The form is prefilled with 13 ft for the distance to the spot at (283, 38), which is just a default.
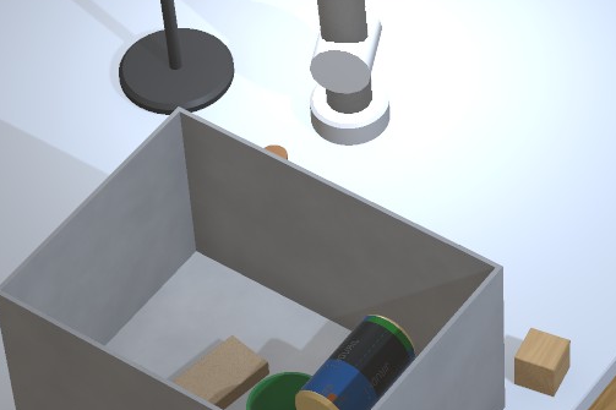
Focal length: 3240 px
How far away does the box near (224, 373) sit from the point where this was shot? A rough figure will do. 11 ft
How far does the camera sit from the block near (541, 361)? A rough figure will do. 11 ft
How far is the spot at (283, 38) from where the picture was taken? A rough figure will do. 12 ft
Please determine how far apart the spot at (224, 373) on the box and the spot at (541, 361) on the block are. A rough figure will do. 1 ft
